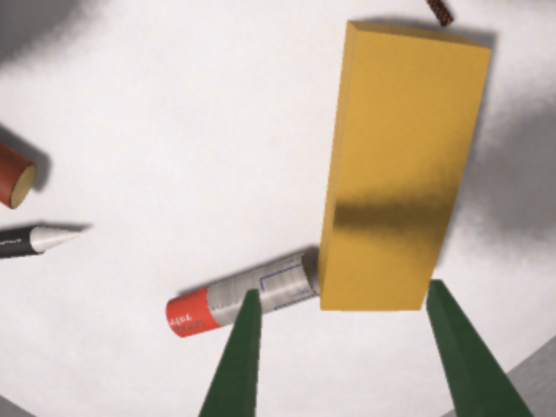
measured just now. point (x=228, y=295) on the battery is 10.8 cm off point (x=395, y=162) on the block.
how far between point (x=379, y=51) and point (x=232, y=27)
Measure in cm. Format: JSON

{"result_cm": 6.3}

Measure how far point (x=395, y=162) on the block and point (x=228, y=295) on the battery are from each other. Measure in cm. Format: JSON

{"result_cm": 10.8}

